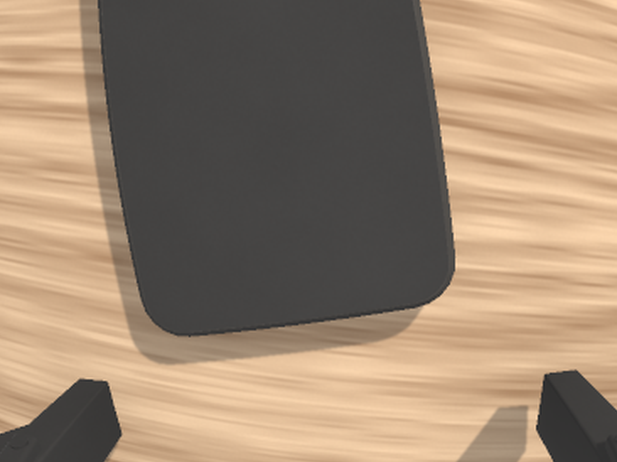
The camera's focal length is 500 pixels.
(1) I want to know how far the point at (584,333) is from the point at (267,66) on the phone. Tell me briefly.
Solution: Looks like 4.1 in.
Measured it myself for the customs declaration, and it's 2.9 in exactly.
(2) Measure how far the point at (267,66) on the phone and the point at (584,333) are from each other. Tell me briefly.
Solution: Straight line: 2.9 in.
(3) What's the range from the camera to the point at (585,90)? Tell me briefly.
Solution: 2.9 in.
